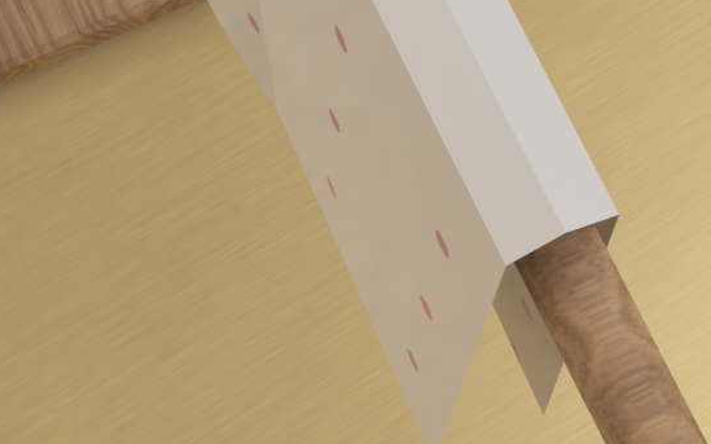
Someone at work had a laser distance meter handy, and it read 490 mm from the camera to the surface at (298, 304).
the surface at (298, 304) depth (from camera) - 490 mm
